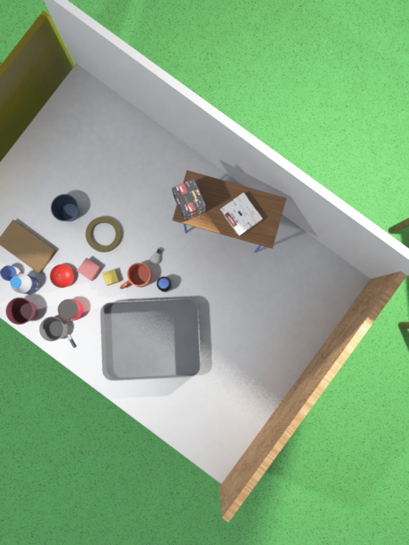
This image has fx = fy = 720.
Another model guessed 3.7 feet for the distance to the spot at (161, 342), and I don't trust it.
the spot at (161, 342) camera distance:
7.2 feet
